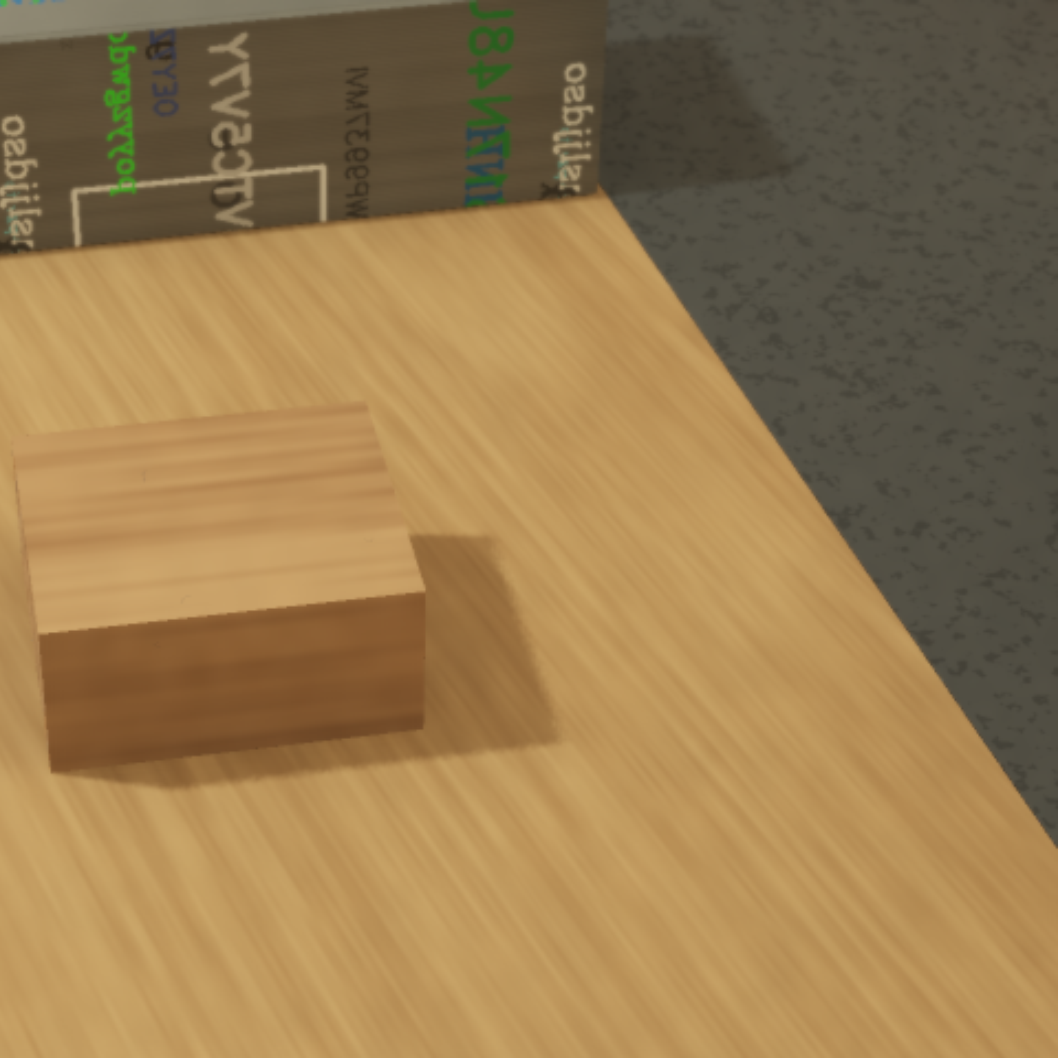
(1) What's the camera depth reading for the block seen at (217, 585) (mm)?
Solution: roughly 344 millimetres
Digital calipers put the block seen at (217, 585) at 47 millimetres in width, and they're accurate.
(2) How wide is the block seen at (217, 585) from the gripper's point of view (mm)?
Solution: 47 millimetres
